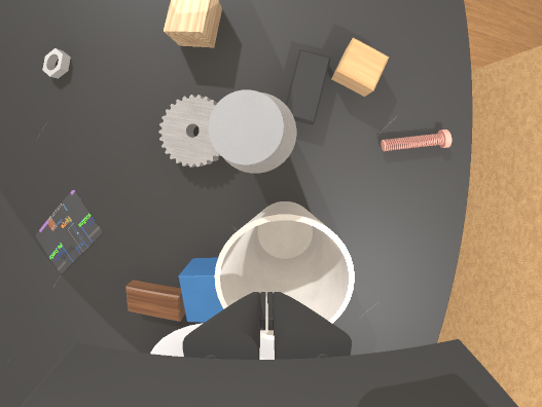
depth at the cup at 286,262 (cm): 25.4
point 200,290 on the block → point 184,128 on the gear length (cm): 12.6
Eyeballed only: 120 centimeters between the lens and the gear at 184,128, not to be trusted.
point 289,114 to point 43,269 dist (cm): 32.3
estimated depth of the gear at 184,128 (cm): 23
